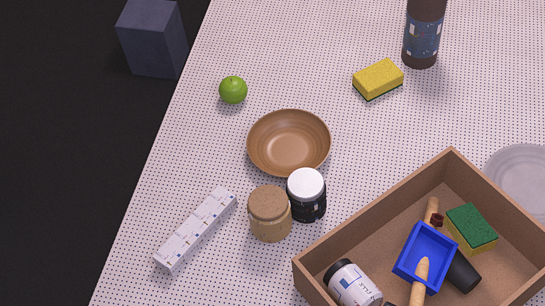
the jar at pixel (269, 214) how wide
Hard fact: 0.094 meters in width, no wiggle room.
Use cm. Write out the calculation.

Real size ~ 9.4 cm (as stated)
There's nothing to calculate: the width is 9.4 cm.
